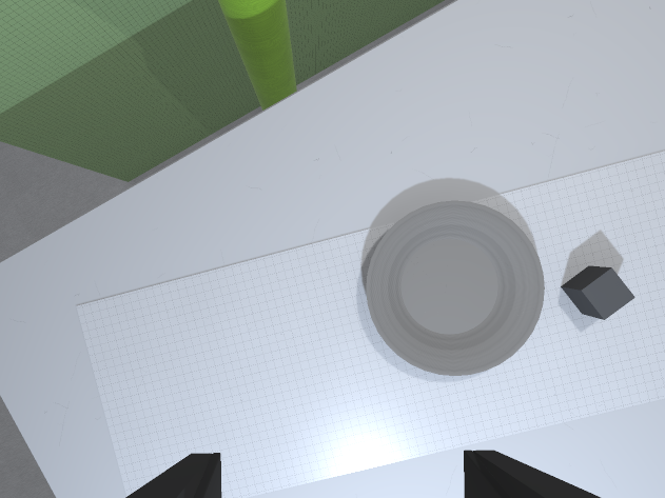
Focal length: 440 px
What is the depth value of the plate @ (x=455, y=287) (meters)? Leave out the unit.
0.45

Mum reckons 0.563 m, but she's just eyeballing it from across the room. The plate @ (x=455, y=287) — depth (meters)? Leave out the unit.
0.45

